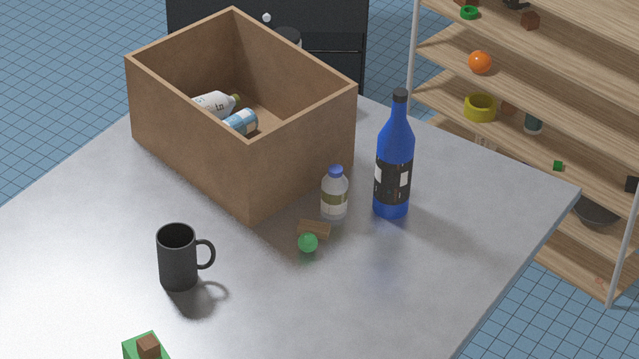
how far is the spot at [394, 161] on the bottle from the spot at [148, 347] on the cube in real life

~0.64 m

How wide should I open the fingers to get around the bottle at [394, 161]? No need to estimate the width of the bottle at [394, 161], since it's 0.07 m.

0.07 m

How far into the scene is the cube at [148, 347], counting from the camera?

~1.86 m

